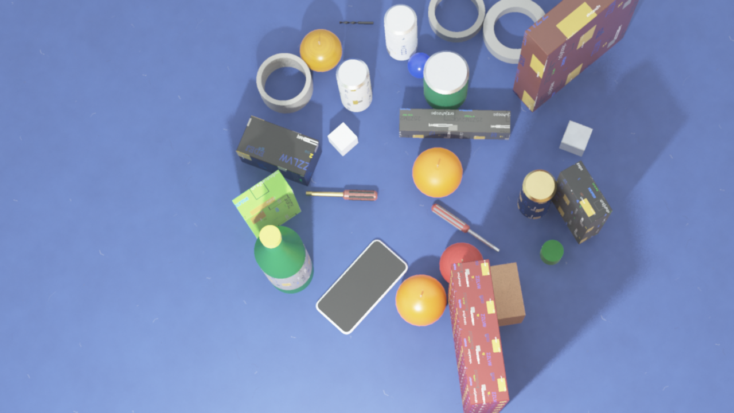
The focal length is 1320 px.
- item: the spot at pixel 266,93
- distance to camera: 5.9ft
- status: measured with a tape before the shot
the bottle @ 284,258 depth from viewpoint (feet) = 5.1
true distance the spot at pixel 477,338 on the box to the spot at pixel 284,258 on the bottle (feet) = 0.9
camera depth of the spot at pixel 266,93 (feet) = 5.9
